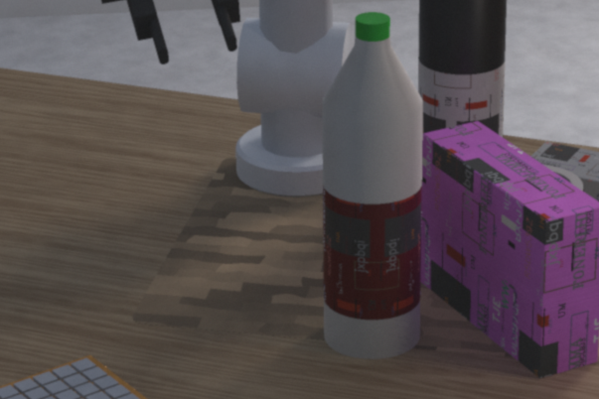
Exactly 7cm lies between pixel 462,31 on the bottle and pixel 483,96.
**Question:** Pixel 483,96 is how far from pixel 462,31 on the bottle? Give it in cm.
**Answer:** 7 cm

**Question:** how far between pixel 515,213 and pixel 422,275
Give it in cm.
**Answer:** 19 cm

